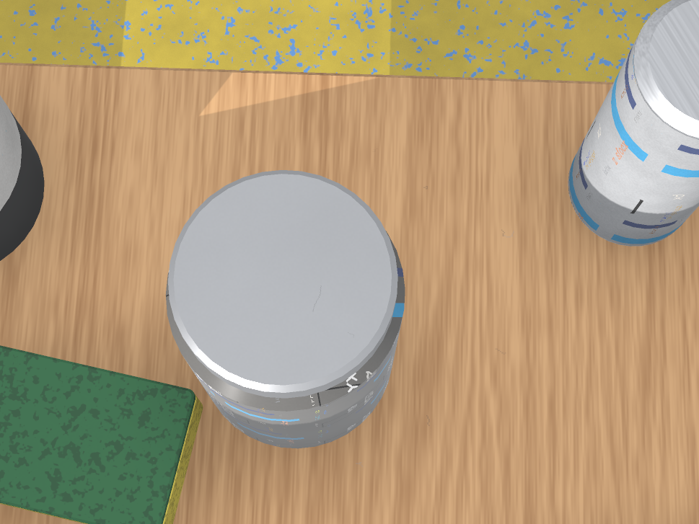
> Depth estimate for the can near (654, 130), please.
About 42 centimetres
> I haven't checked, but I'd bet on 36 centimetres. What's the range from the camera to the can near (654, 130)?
About 42 centimetres
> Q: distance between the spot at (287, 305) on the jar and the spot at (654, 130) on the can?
About 14 centimetres
